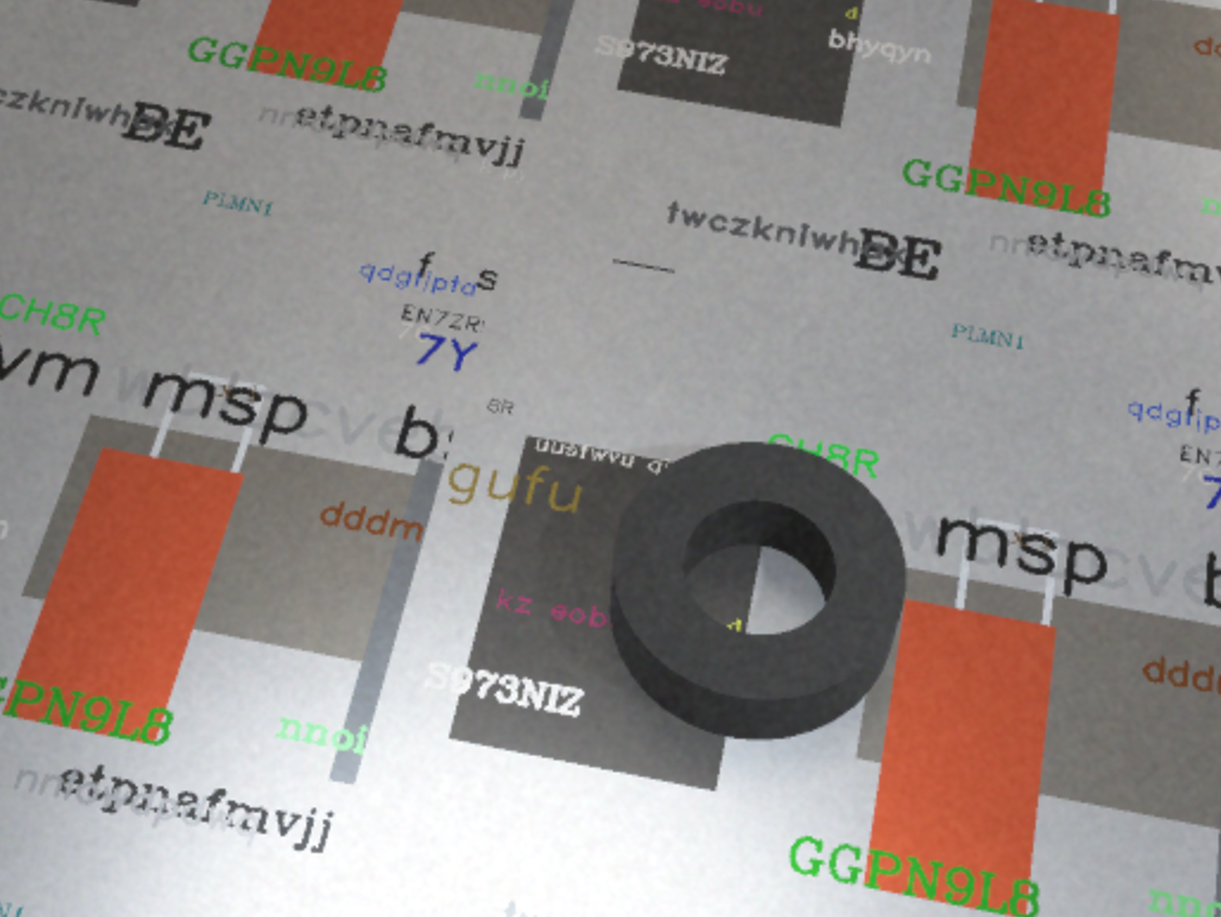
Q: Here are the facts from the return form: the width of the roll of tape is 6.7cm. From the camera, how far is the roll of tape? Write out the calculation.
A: Actual span ≈ 6.7 cm (as stated)
Edges: (611, 591), (903, 591)
Apparent span = 903 - 611 = 292 px
Focal length ≈ 2370 px
Depth = focal length × actual span / apparent span = 2370 × 6.7 / 292 = 54.4 cm
